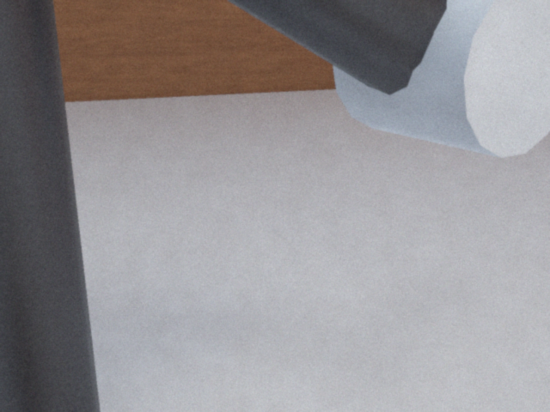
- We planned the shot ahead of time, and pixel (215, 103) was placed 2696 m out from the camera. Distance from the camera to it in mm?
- I think there's been a mix-up: it looks like 2696 millimetres, not 2696 m.
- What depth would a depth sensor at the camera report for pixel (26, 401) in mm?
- 406 millimetres.
